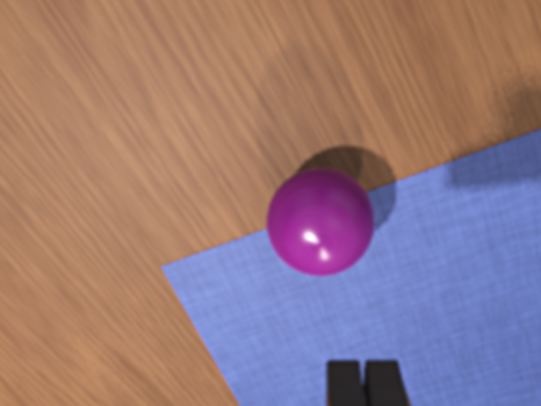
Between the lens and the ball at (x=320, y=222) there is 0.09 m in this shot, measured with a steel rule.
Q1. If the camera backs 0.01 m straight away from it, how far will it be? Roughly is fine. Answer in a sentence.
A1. Going by the figure you gave, it's 0.1 m.

